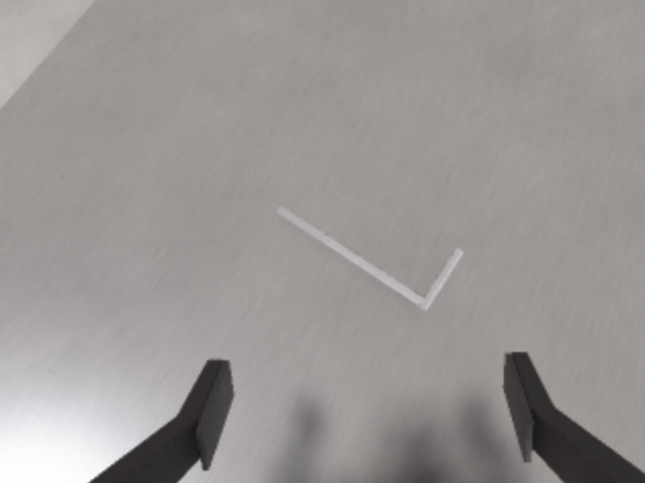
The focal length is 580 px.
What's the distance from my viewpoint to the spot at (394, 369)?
25.4 cm.
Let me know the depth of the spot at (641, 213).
25.7 cm or so.
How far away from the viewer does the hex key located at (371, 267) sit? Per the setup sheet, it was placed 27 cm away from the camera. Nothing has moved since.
You said it's 27 cm.
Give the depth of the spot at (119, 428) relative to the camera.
Depth: 27 cm.
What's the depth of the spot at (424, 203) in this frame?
28 cm from the camera.
